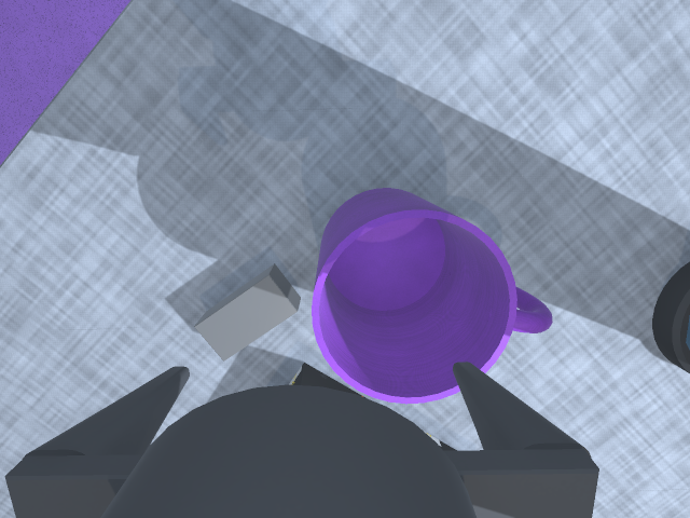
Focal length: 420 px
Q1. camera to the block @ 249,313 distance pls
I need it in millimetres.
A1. 248 mm

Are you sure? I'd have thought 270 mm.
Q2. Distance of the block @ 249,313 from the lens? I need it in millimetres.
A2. 248 mm

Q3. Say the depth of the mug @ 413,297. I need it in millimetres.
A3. 270 mm

